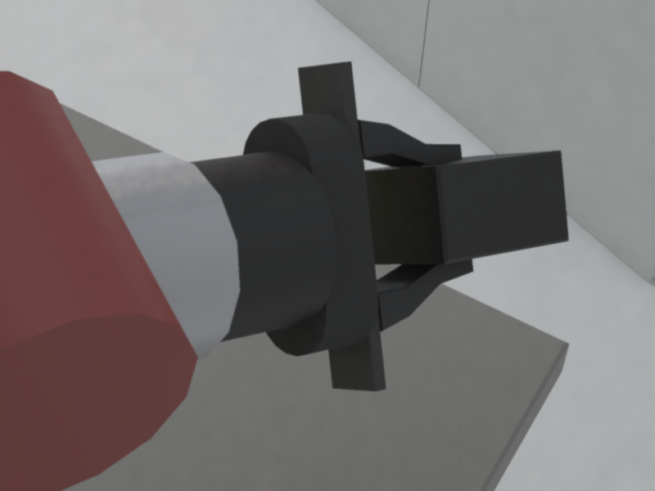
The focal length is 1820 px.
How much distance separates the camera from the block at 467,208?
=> Roughly 67.5 cm.
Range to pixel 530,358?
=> Pixel 530,358 sits about 86.5 cm away.
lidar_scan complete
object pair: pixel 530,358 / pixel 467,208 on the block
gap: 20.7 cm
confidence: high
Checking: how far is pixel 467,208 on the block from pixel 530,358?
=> No need to estimate: it's 20.7 cm.
